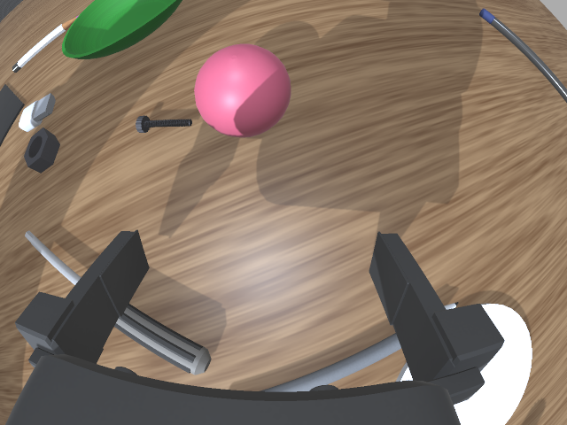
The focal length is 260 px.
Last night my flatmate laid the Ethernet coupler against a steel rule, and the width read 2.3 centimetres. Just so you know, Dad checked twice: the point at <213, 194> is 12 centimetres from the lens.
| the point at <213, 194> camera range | 12 centimetres |
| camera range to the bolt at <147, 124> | 12 centimetres |
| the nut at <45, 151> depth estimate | 12 centimetres |
